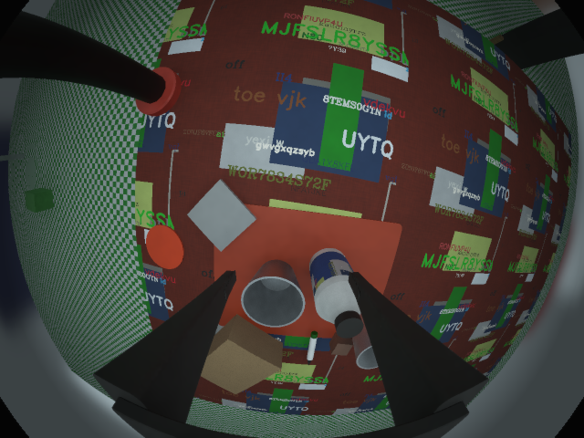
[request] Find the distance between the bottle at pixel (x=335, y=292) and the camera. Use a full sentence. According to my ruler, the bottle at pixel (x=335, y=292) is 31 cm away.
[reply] The camera depth at the bottle at pixel (x=335, y=292) is 31 cm.
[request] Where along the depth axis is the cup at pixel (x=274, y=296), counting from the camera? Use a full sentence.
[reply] The cup at pixel (x=274, y=296) sits 46.6 cm from the camera.
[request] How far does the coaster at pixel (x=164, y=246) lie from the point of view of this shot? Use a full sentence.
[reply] The distance from the camera to the coaster at pixel (x=164, y=246) is 46.3 cm.
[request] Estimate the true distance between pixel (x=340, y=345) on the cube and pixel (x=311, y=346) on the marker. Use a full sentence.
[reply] The distance from pixel (x=340, y=345) on the cube to pixel (x=311, y=346) on the marker is 8.3 cm.
